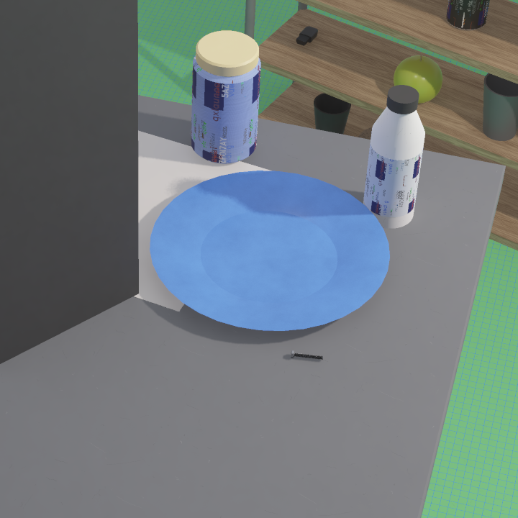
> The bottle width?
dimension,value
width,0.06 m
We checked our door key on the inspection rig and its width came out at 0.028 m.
0.06 m
